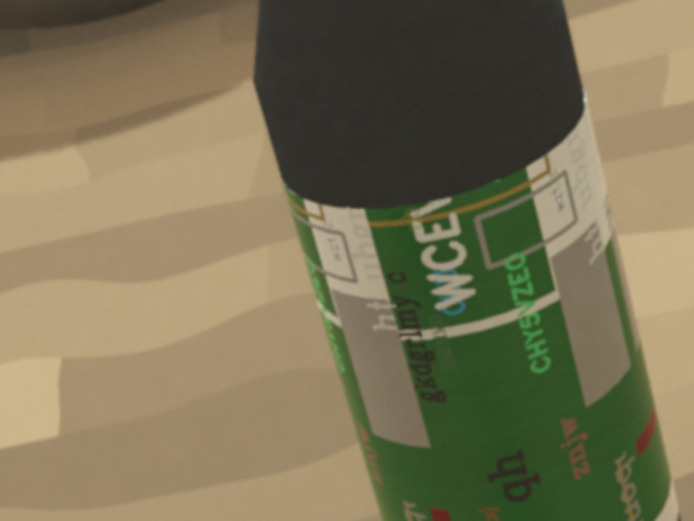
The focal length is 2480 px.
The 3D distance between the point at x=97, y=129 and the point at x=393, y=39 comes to 30.3 centimeters.
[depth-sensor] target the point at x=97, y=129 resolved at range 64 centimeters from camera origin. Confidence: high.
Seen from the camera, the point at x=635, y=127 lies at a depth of 56.2 centimeters.
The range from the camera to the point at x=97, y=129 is 64 centimeters.
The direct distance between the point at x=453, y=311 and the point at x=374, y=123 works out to 3.2 centimeters.
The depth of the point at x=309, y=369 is 50.3 centimeters.
